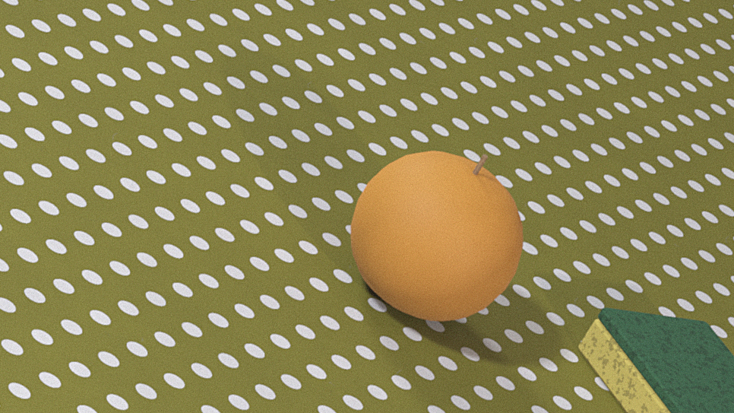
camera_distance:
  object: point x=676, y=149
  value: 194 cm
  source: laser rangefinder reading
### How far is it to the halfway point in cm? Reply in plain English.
That would be 97 cm.

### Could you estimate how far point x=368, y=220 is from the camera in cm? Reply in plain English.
That's 162 cm.

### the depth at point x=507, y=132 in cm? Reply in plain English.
That's 185 cm.

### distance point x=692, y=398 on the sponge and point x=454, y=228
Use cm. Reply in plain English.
I get 14 cm.

